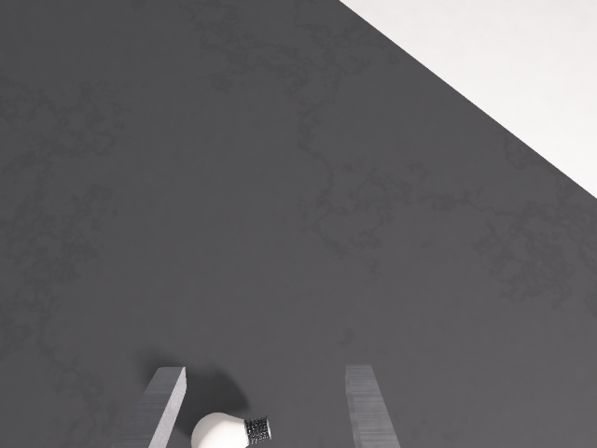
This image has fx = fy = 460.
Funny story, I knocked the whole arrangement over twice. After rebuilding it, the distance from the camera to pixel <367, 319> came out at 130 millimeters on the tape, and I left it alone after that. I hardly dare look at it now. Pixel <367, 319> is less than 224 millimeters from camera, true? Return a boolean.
true
